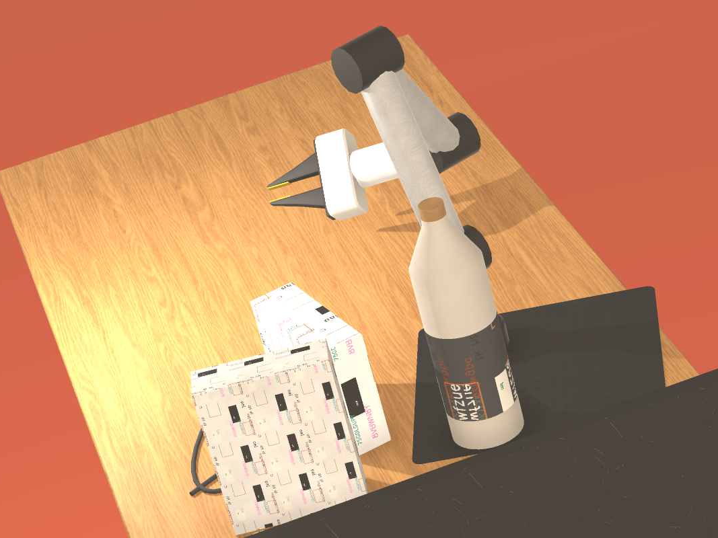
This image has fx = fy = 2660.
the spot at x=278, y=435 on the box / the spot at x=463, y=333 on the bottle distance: 0.24 metres
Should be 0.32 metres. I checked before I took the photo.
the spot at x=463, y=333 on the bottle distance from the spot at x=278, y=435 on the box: 0.32 metres
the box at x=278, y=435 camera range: 4 metres
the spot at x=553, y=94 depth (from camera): 7.71 metres
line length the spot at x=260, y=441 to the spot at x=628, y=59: 4 metres
